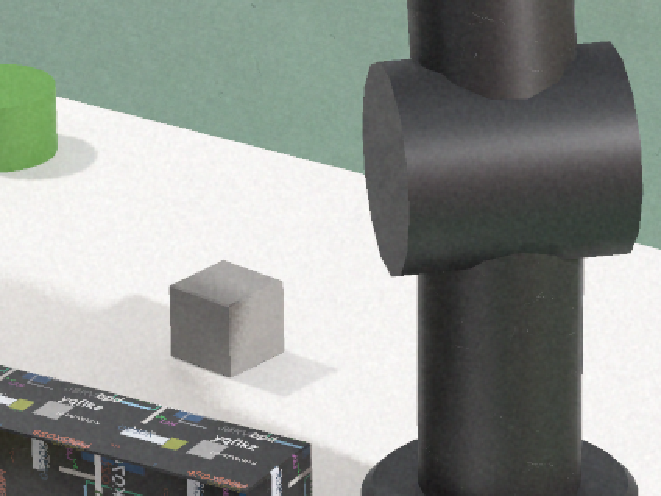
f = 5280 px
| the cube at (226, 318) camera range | 2.12 m. |
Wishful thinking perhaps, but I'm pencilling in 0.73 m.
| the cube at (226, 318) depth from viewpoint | 2.12 m. |
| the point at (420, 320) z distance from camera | 1.93 m. |
